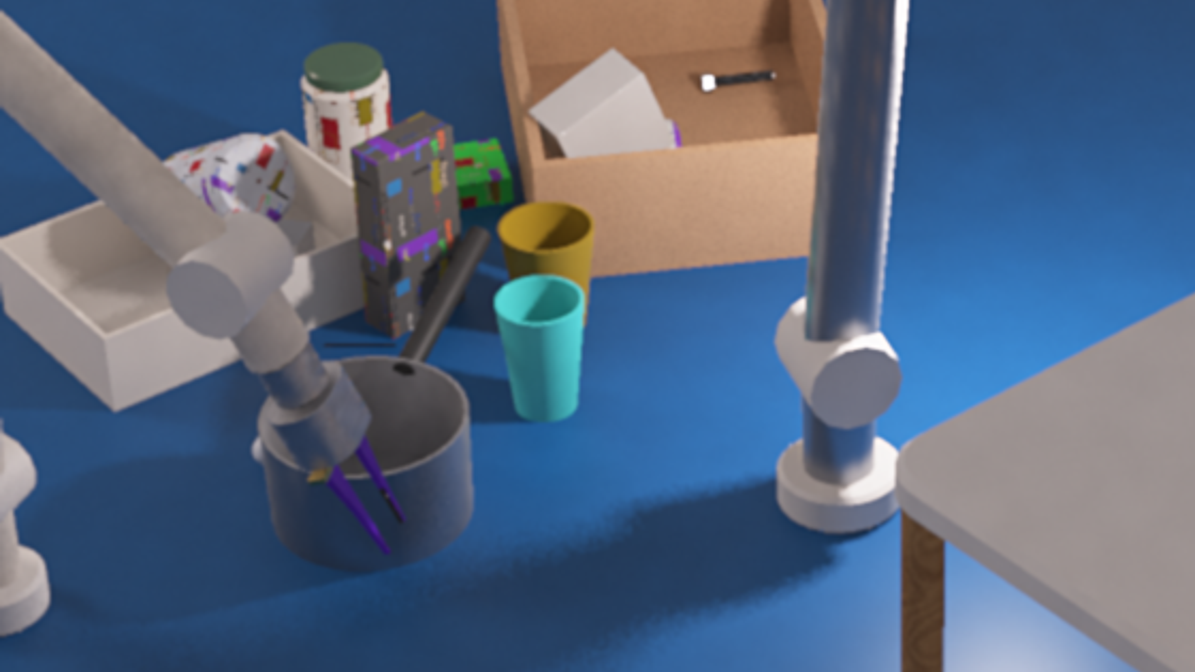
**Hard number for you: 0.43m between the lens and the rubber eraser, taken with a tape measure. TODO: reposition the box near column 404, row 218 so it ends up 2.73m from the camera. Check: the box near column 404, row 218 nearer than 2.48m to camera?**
No.

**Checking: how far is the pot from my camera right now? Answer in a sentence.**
The camera is 3.03m from the pot.

